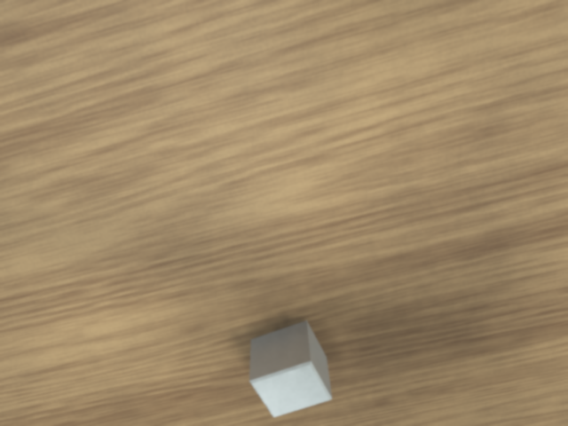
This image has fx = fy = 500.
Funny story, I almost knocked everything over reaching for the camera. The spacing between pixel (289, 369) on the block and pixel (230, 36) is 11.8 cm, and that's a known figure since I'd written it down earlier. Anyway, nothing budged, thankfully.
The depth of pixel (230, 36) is 14.7 cm.
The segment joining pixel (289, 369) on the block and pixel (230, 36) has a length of 11.8 cm.
